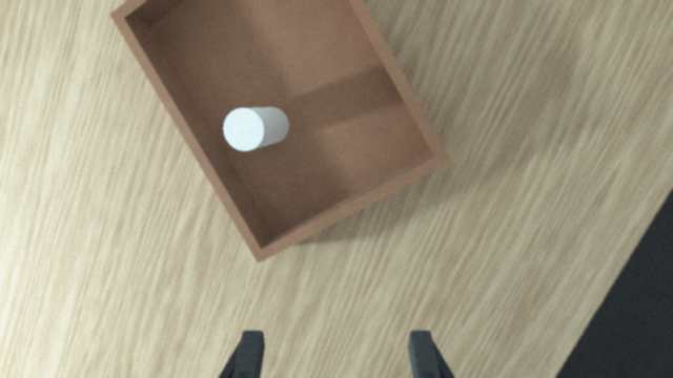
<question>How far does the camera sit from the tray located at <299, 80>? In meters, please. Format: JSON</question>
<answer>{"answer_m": 0.31}</answer>
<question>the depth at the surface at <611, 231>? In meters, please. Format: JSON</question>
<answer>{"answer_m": 0.3}</answer>
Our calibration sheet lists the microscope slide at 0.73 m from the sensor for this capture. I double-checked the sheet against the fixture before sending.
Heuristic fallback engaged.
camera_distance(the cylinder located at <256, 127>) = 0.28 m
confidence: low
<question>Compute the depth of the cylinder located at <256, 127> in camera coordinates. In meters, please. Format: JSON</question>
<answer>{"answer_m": 0.27}</answer>
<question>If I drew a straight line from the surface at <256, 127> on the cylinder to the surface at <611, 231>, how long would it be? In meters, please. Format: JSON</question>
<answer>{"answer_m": 0.24}</answer>
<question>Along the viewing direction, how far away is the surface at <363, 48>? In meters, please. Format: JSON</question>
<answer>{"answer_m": 0.3}</answer>
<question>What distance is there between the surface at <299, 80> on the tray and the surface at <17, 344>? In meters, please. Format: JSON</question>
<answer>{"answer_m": 0.35}</answer>
